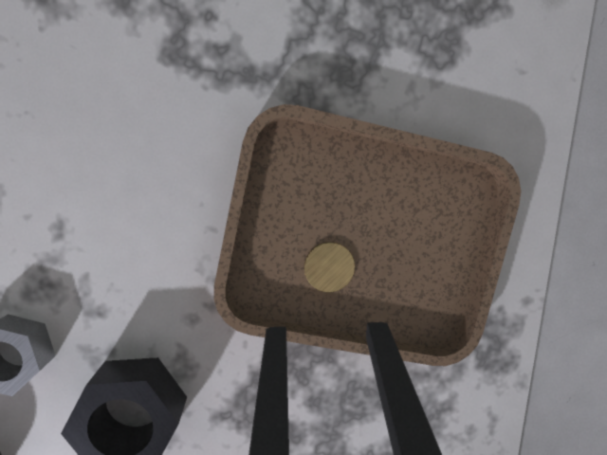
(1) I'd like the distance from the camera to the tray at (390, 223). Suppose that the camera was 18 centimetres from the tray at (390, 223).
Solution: 18 centimetres
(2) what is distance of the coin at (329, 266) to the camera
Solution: 17.8 centimetres
